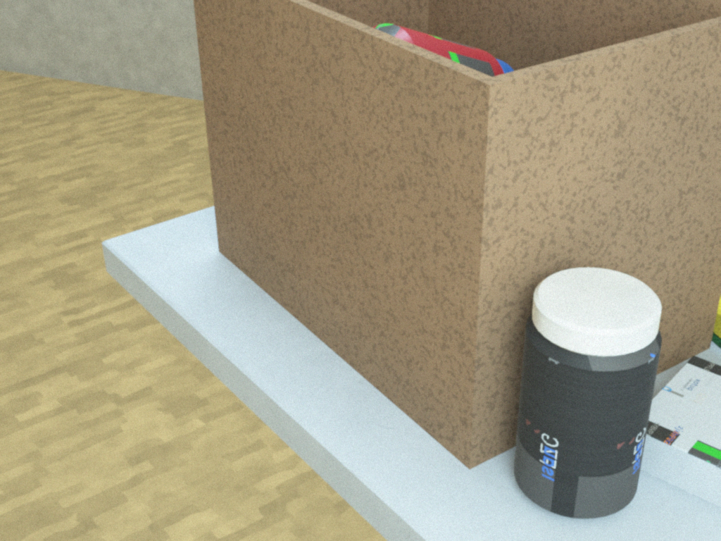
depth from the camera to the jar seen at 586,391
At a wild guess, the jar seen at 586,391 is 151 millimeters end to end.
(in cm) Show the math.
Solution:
Physical size: about 12.7 cm
Edge pixels: (563, 515), (604, 269)
Size in pixels = sqrt((604 - 563)^2 + (515 - 269)^2) = 249 px
Focal length: about 990 px
Distance = focal length * physical size / size in pixels = 990 * 12.7 / 249 = 50.5 cm
